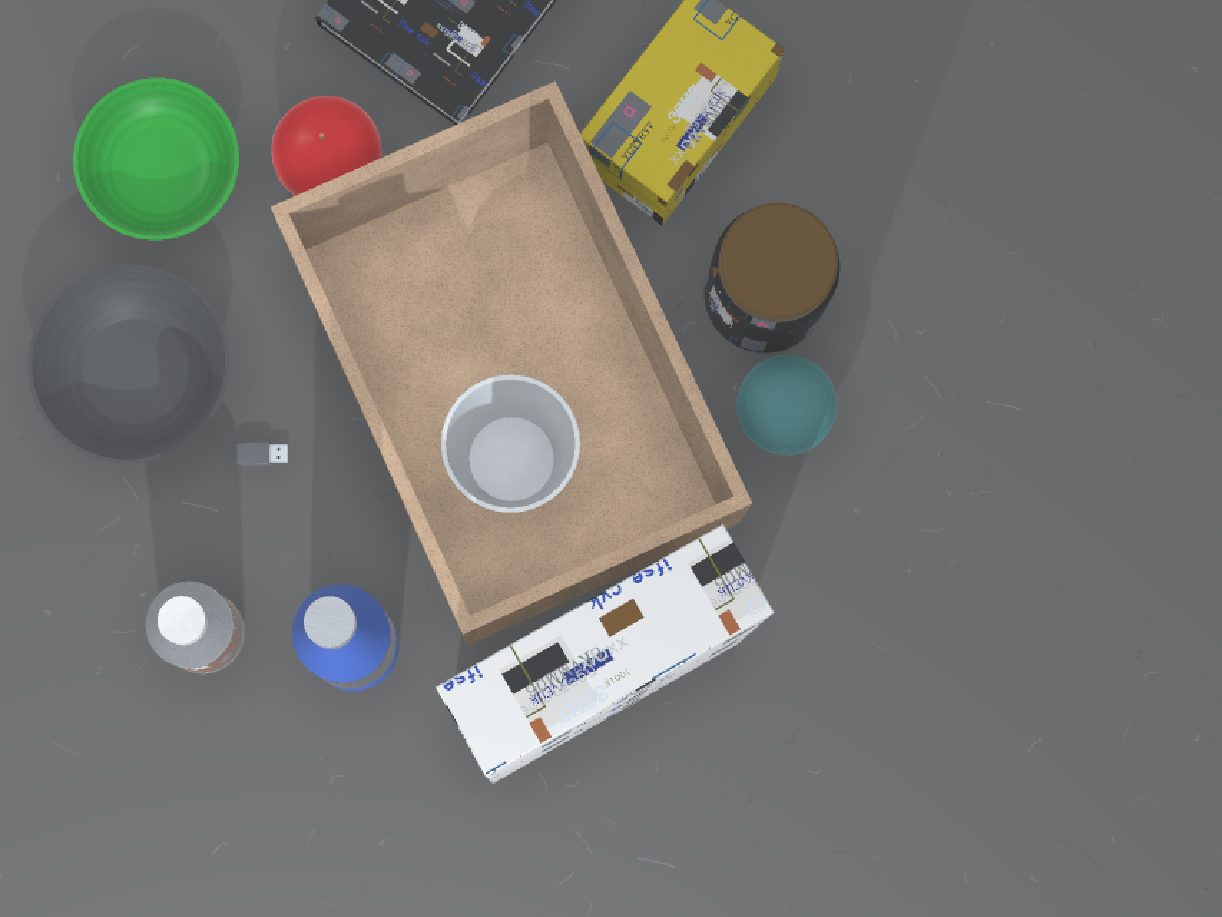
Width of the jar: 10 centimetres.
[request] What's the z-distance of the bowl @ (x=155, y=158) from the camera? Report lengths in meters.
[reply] About 2.42 meters
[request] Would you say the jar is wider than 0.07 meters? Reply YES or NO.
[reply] YES
